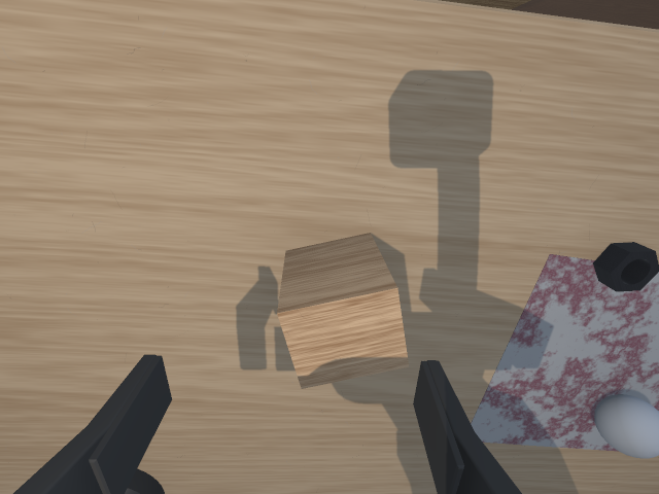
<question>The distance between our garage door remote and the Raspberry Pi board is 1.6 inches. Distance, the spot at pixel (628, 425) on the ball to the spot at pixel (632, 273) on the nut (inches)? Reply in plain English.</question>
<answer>Somewhere around 5.2 inches.</answer>
